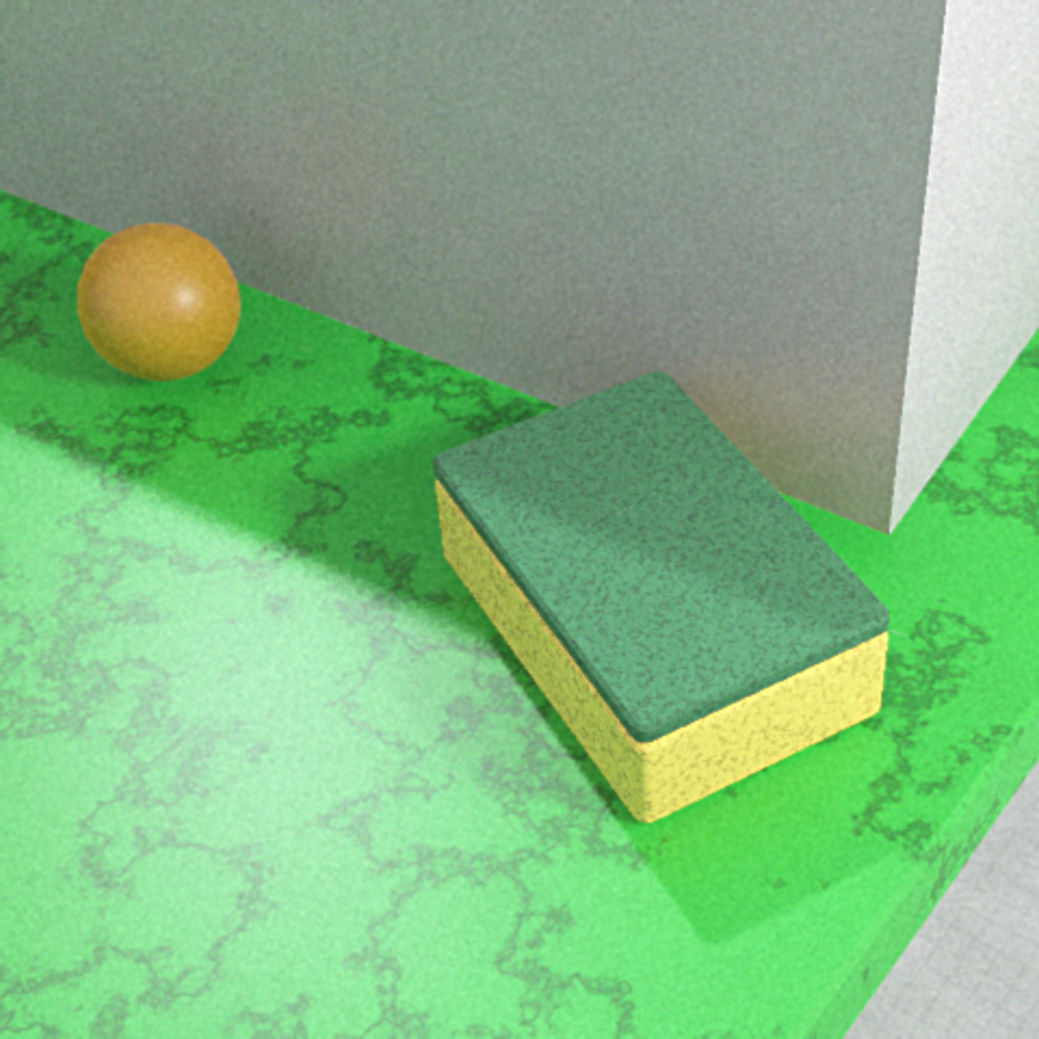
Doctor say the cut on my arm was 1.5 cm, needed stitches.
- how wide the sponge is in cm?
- The sponge measures 7.2 cm across.
